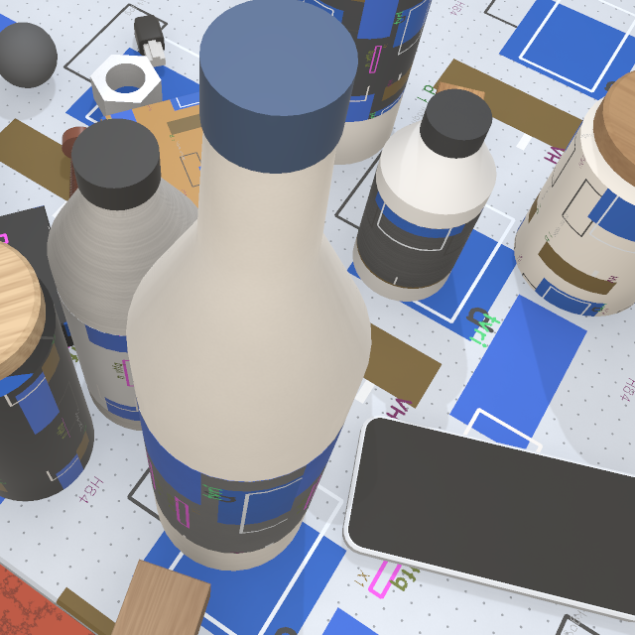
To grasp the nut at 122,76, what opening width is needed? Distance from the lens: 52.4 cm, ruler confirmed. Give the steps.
Distance ~ 52.4 cm (your figure)
Endpoints: (92, 89), (156, 73)
Size in the image = sqrt((156 - 92)**2 + (89 - 73)**2) = 66 px
Focal length ~ 840 px
True size = distance * size in the image / focal length = 52.4 * 66 / 840 = 4.1 cm
